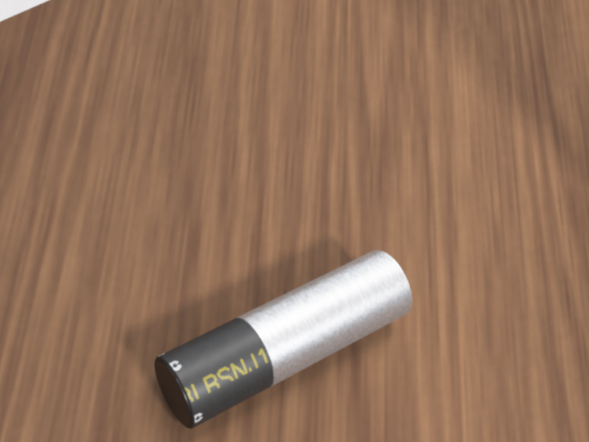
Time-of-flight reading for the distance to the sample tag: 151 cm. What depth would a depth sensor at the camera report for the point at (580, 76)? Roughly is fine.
25 cm.
